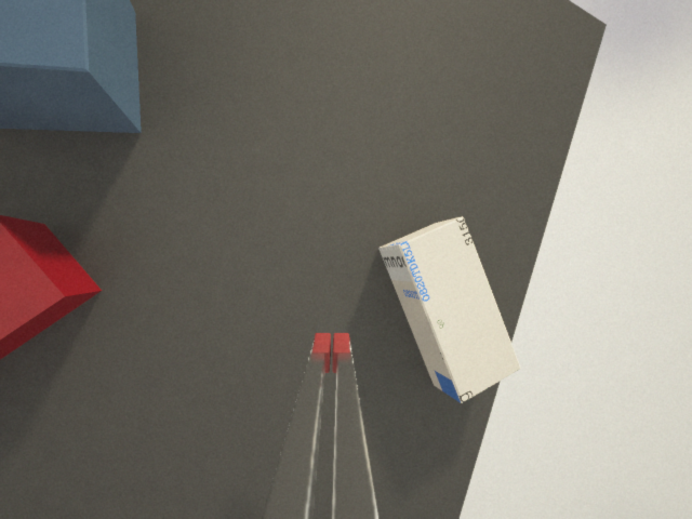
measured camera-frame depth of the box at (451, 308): 175 millimetres.
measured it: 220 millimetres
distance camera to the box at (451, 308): 220 millimetres.
